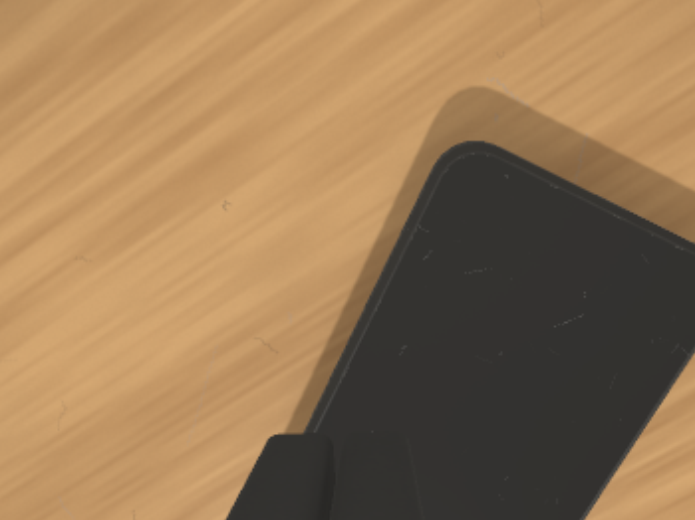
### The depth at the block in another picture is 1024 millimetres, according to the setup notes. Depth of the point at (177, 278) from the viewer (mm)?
About 165 millimetres.

